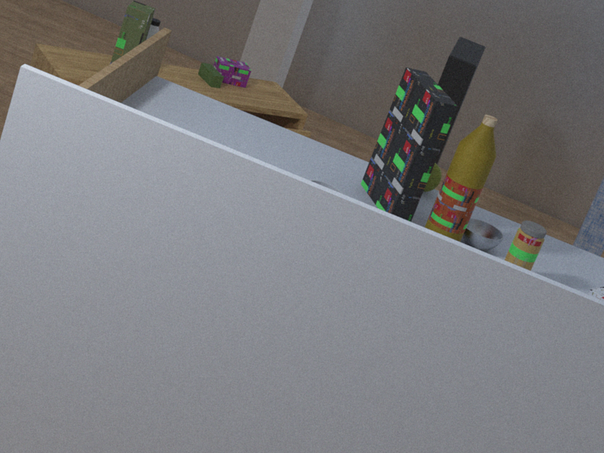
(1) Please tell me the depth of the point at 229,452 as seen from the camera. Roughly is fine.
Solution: 9 ft
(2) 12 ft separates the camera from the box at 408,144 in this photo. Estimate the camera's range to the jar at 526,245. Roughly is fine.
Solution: 12 ft
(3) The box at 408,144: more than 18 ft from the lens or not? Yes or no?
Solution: no
